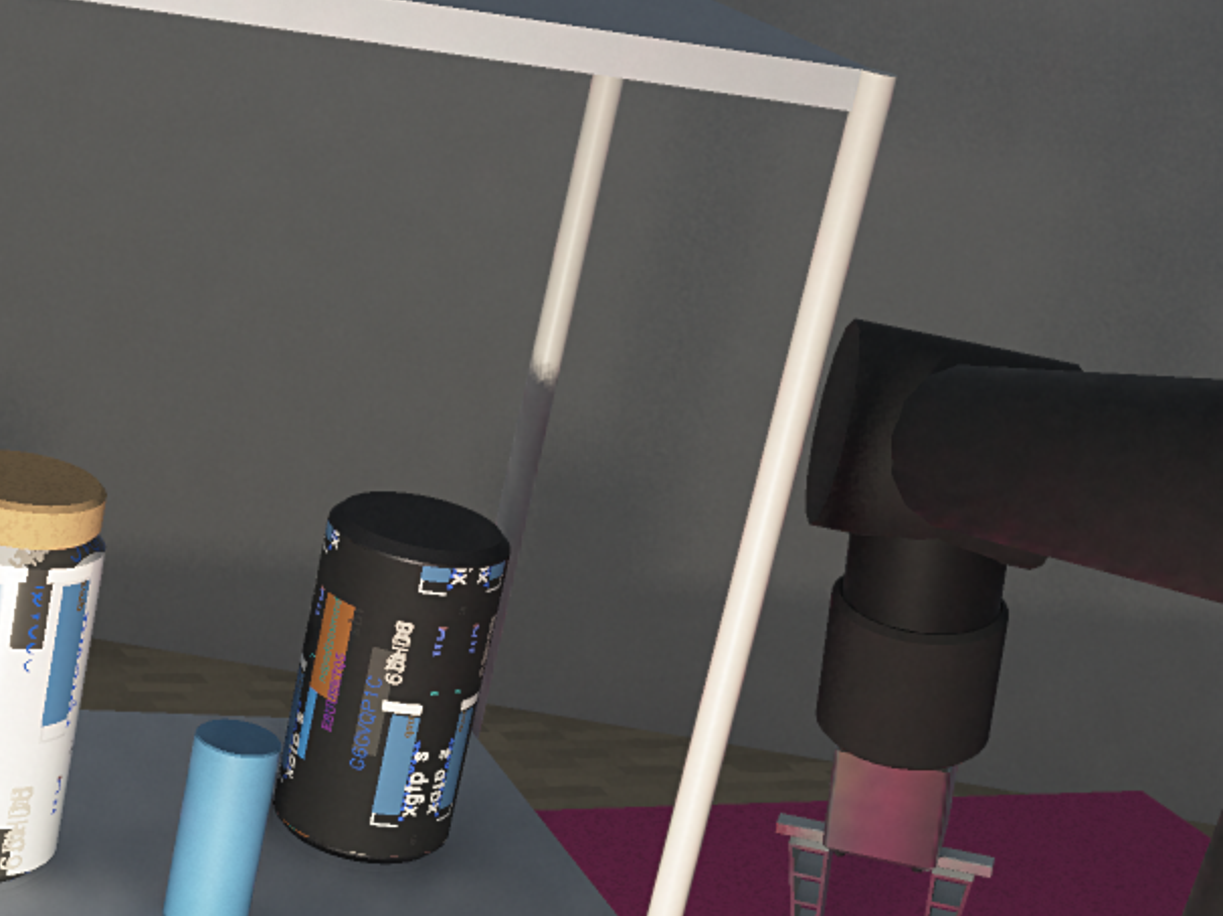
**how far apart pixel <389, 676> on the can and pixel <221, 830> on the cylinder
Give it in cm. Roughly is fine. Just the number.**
9

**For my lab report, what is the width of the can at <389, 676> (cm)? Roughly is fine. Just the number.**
6

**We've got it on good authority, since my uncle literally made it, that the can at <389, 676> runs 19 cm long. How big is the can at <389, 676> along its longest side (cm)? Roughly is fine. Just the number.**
19

